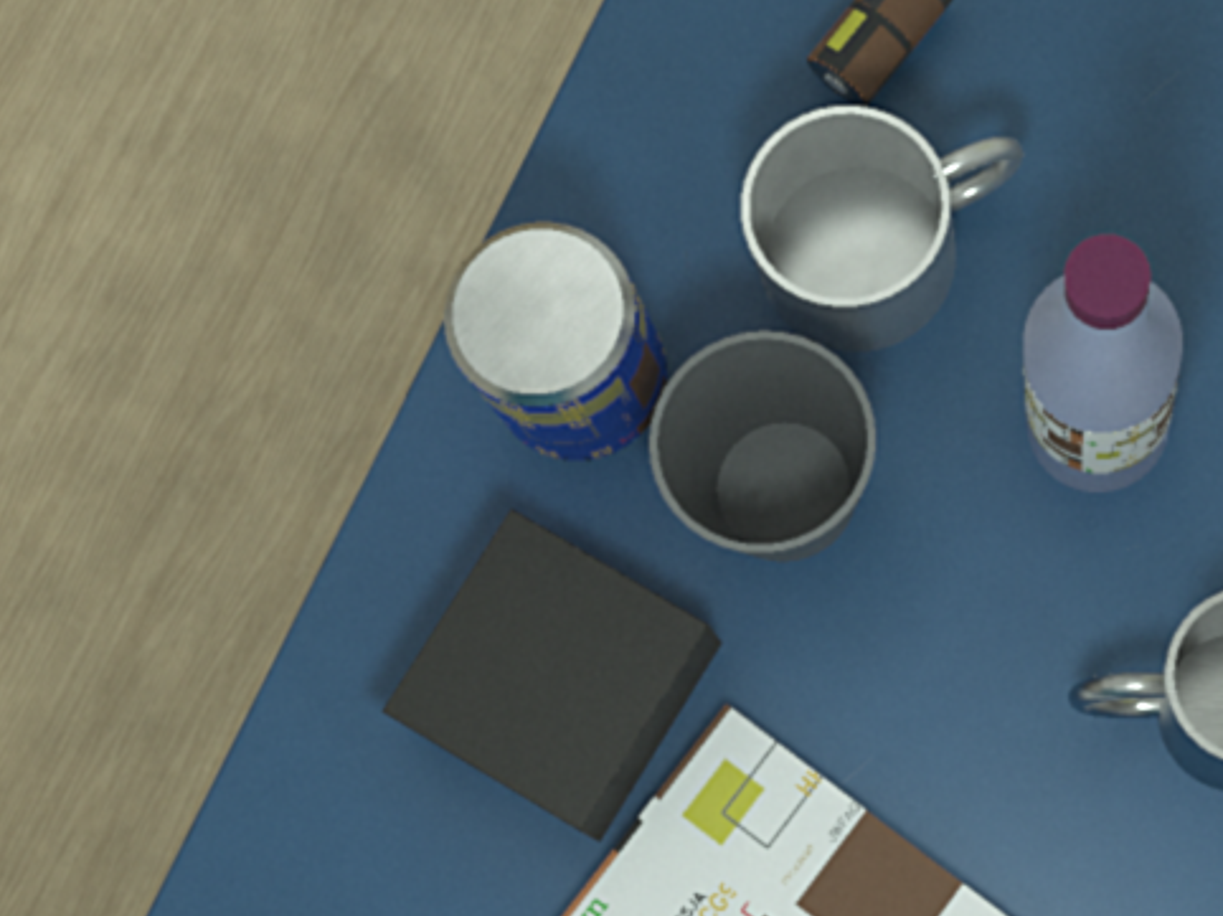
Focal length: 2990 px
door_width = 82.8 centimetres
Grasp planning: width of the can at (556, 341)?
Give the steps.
Depth ~ 115.3 cm
Edge pixels: (475, 386), (638, 298)
Size in pixels = sqrt((638 - 475)**2 + (386 - 298)**2) = 185 px
Physical size = depth * size in pixels / focal length = 115.3 * 185 / 2990 = 7.1 cm
